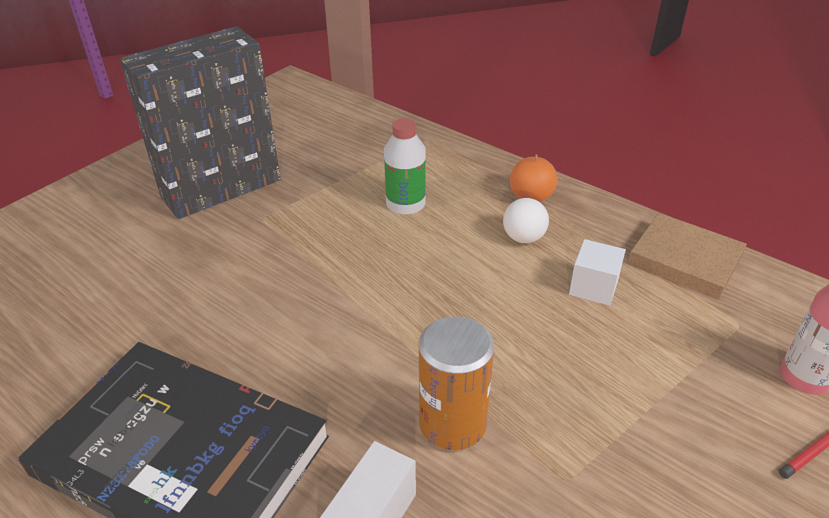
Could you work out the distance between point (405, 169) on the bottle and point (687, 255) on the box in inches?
14.2
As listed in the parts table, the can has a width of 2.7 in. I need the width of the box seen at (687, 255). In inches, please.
4.8
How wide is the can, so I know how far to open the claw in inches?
2.7
